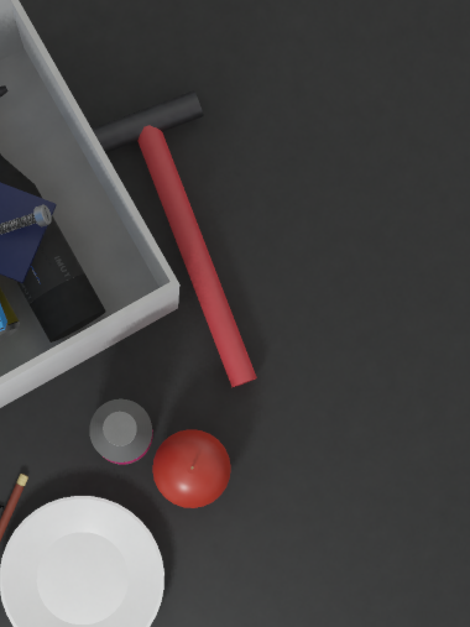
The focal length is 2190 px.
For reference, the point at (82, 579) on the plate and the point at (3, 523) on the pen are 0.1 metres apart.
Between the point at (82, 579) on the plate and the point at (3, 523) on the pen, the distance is 0.1 metres.
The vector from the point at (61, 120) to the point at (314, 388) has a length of 0.4 metres.
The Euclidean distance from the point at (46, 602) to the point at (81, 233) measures 0.4 metres.
